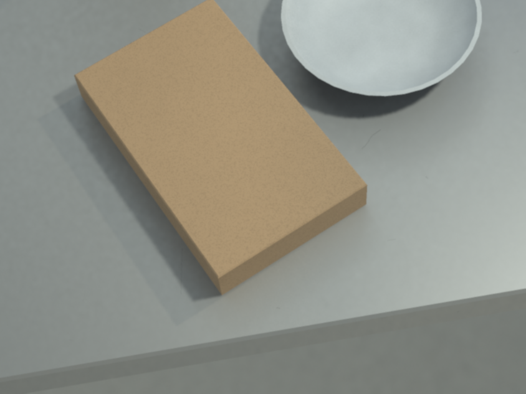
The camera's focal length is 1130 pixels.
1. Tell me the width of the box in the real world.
About 10.9 centimeters
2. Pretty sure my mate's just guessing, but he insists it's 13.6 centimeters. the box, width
About 10.9 centimeters
